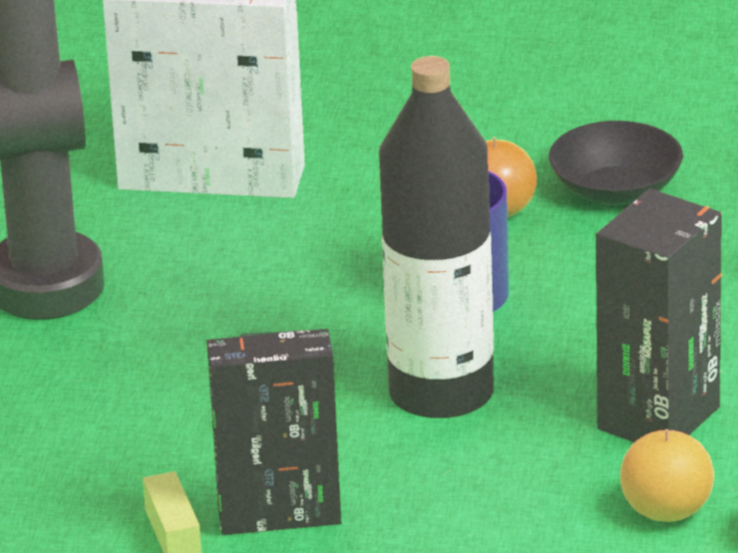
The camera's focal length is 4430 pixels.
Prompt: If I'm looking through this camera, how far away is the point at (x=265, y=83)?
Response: About 3.89 meters.

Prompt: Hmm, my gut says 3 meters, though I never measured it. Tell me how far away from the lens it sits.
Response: About 3.89 meters.

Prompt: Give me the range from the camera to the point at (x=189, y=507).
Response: About 3.51 meters.

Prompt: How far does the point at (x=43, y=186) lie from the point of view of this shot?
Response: About 3.75 meters.

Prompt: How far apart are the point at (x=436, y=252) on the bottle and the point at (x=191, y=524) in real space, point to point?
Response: About 0.3 meters.

